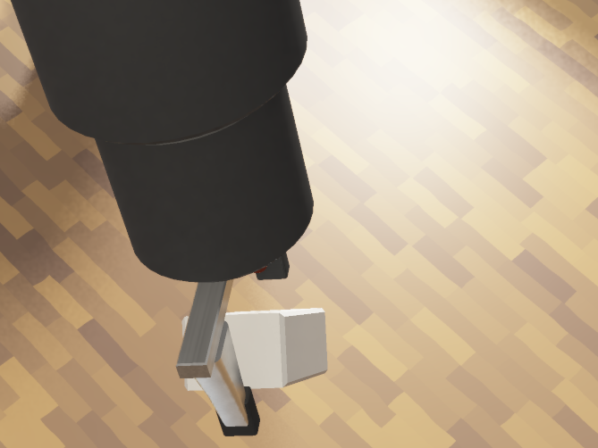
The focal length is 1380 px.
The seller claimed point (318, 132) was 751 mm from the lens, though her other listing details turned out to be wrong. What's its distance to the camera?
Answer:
838 mm
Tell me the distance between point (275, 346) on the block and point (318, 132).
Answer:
432 mm
